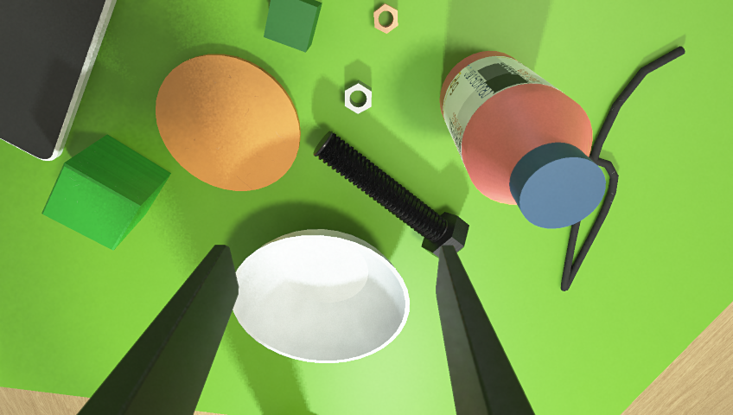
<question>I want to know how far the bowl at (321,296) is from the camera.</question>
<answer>The distance between the lens and the bowl at (321,296) is 33.1 cm.</answer>
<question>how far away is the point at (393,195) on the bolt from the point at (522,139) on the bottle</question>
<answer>Taking depth into account, the point at (522,139) on the bottle and the point at (393,195) on the bolt are 11.3 cm apart.</answer>
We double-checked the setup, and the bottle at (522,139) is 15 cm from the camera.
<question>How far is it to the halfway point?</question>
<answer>It works out to 7.5 cm.</answer>
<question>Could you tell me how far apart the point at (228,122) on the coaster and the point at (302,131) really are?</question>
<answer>The distance from the point at (228,122) on the coaster to the point at (302,131) is 4.7 cm.</answer>
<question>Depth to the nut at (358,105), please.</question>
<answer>The nut at (358,105) sits 23.9 cm from the camera.</answer>
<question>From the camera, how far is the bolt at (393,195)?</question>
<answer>In camera coordinates, the bolt at (393,195) has a depth of 25.2 cm.</answer>
